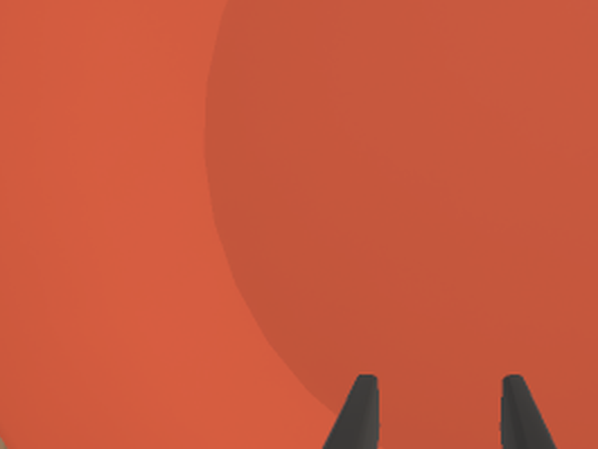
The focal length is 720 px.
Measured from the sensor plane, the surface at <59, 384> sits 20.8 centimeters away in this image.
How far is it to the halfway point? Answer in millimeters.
104mm
